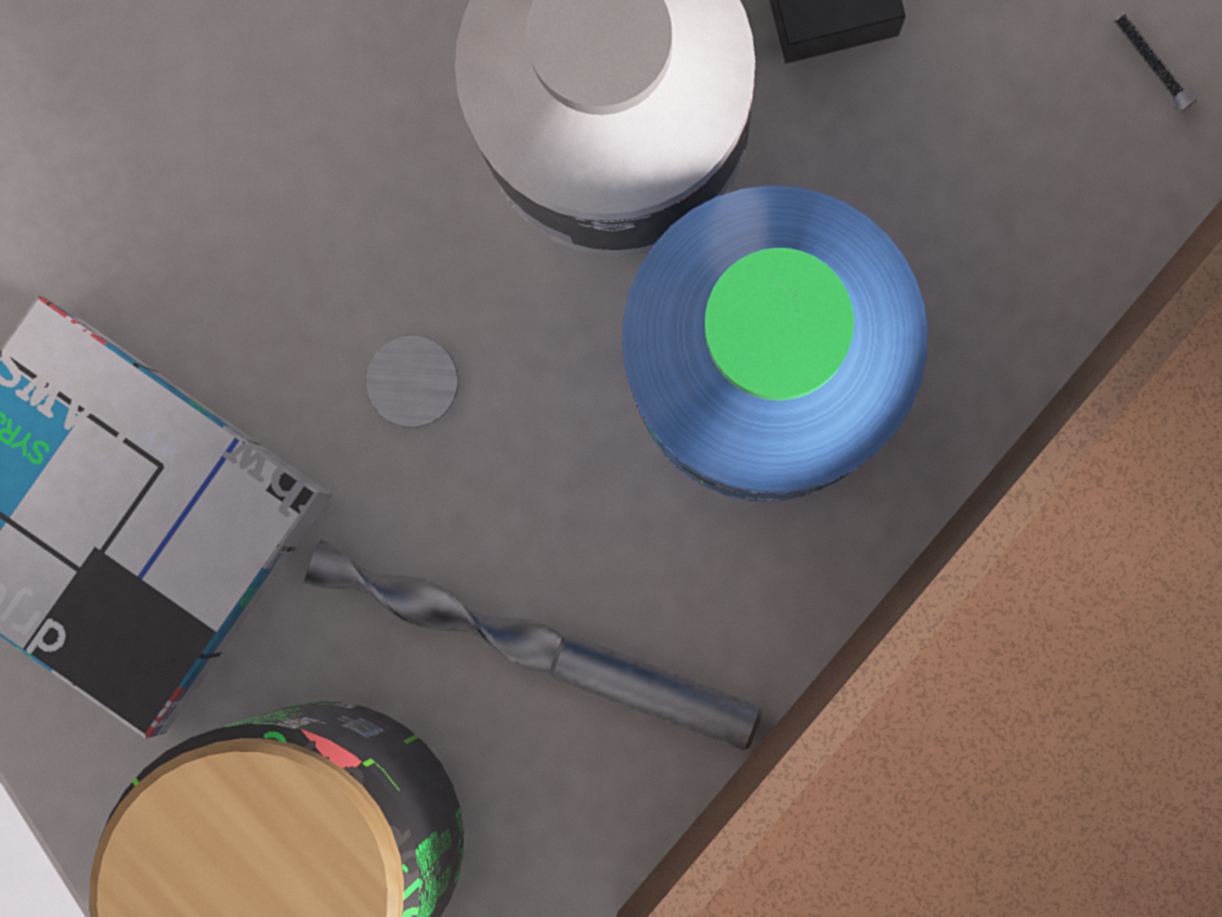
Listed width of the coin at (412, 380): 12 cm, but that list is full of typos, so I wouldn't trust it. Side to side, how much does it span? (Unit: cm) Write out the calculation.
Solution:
Depth ≈ 80.0 cm
Edge pixels: (379, 414), (443, 349)
Apparent size = √((443 − 379)² + (414 − 349)²) = 91 px
Focal length ≈ 3290 px
True size = depth × apparent size ÷ focal length = 80.0 × 91 ÷ 3290 = 2.2 cm
